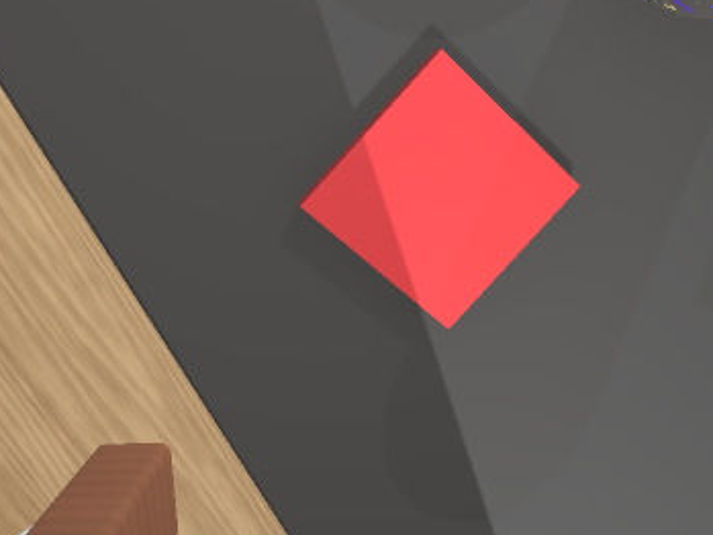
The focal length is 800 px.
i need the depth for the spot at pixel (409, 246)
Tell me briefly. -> Roughly 12.4 inches from the viewpoint.
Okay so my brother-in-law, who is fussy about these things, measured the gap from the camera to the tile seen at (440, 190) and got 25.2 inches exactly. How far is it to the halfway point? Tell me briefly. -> That comes to 12.6 inches.
